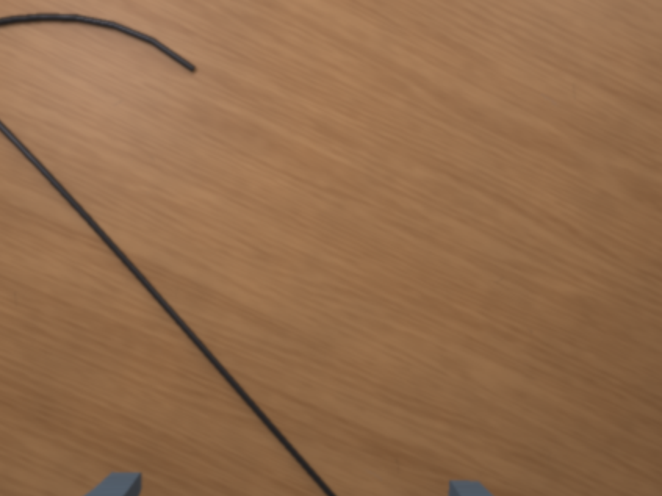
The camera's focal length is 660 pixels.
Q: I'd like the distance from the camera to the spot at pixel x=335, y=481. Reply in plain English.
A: About 43.3cm from the camera.
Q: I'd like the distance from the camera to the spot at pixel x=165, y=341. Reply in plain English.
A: Close to 41.9cm.
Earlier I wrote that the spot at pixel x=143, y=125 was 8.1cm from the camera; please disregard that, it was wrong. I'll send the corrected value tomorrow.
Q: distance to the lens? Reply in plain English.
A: It's about 41.1cm away.
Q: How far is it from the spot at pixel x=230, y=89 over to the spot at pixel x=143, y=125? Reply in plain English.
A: That's roughly 5.9cm.
